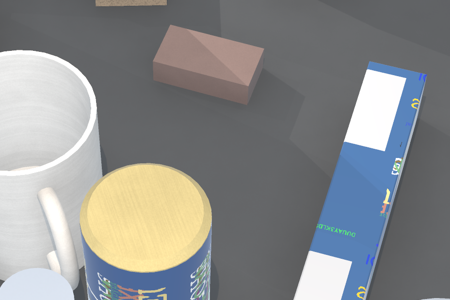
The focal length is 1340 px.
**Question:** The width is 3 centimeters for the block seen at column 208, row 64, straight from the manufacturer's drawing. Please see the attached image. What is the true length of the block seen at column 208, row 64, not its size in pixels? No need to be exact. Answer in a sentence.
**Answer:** It's 5 centimeters long.

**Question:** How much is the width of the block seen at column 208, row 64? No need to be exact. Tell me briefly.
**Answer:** 3 centimeters

